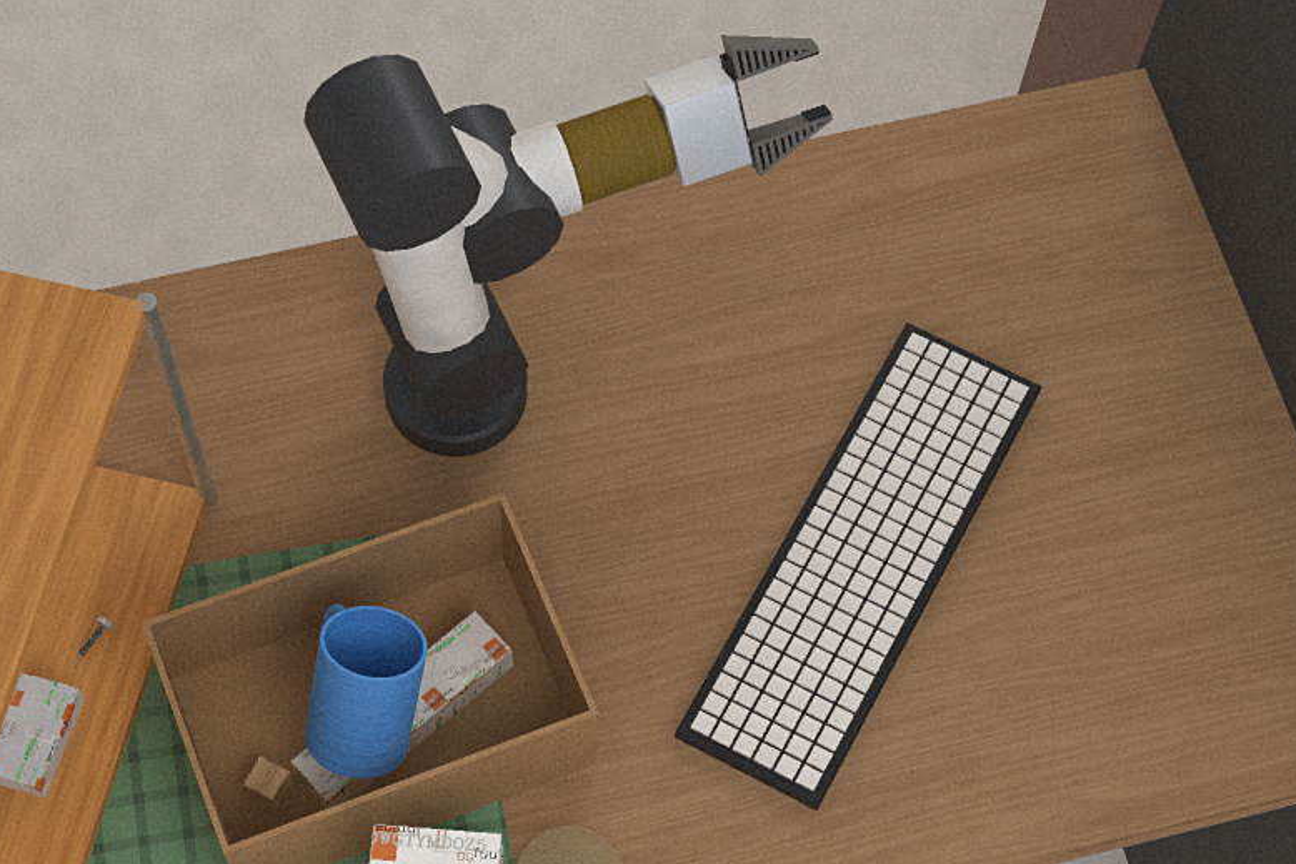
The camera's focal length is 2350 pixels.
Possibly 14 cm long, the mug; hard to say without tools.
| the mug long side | 13 cm |
